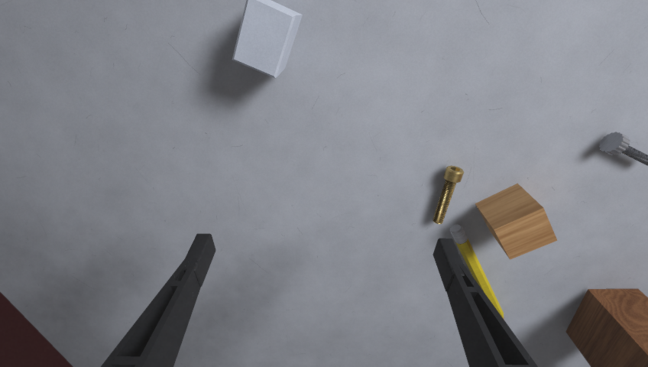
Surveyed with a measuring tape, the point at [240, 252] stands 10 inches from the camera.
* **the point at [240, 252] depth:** 10 inches
